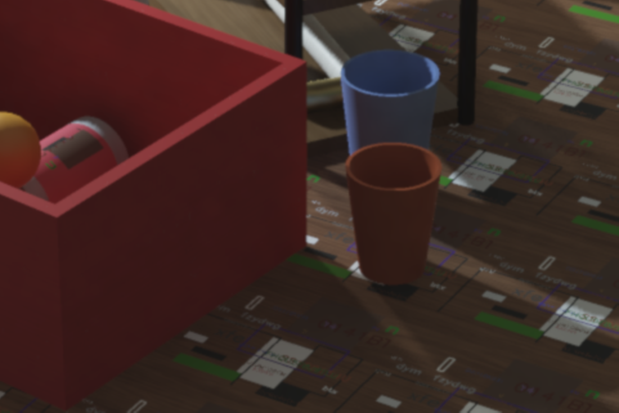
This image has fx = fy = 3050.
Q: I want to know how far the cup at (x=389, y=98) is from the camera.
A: About 2.47 metres.
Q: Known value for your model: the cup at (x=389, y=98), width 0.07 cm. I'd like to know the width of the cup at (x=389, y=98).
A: 0.07 cm can't be right. It looks like about 0.07 metres.
